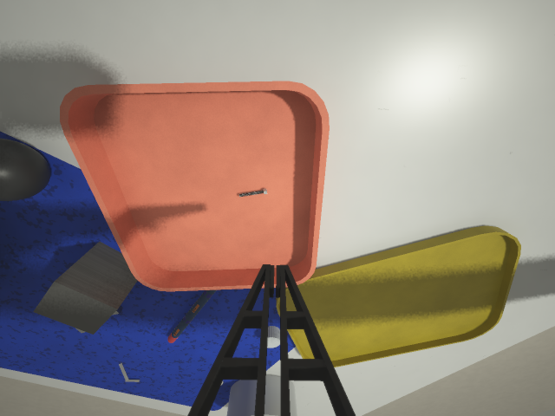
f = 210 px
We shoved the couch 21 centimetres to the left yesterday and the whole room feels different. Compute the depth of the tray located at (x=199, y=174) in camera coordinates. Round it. 17 centimetres
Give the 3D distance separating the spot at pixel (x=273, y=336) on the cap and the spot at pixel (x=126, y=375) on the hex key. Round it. 25 centimetres
